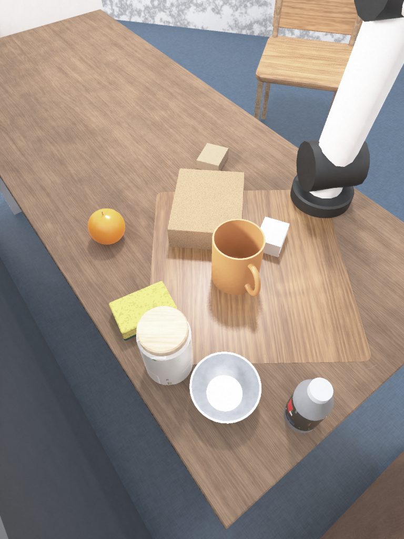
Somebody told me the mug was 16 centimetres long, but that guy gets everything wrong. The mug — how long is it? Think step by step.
Depth ≈ 68.9 cm
Endpoints: (234, 294), (240, 219)
Size in pixels = √((240 − 234)² + (294 − 219)²) = 75 px
Focal length ≈ 380 px
Physical size = depth × size in pixels / focal length = 68.9 × 75 / 380 = 13.6 cm
